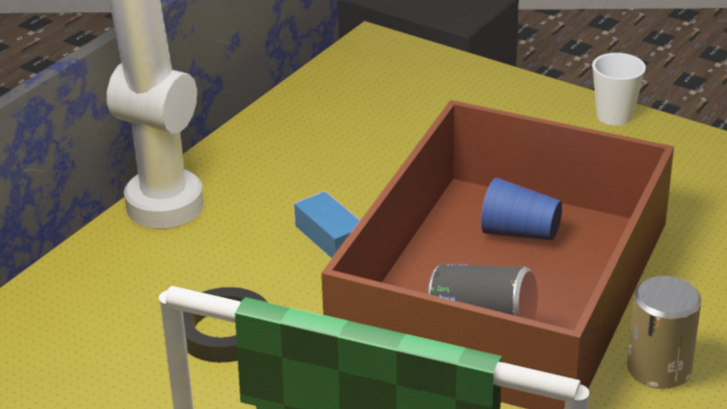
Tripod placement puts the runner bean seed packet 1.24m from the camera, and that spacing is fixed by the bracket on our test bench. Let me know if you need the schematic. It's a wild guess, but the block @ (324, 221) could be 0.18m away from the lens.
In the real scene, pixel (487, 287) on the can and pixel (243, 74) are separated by 0.74m, point to point.
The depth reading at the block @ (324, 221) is 1.96m.
